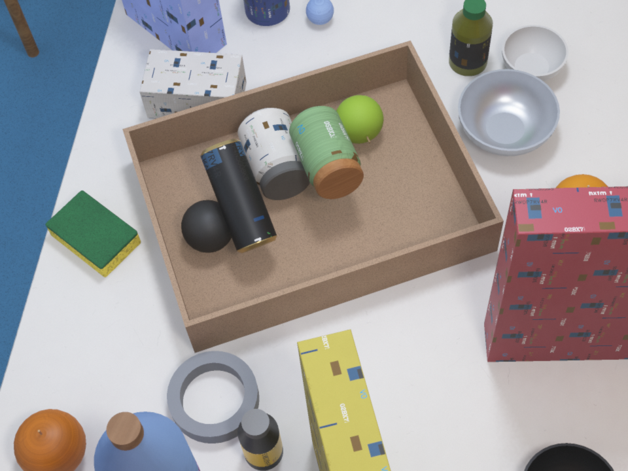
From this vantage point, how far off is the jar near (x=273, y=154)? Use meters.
1.34 metres.

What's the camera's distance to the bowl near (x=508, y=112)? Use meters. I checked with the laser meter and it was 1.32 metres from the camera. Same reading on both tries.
1.32 metres.

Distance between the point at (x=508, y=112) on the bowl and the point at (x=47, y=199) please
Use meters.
1.09 metres.

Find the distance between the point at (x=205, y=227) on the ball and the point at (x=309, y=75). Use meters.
0.23 metres.

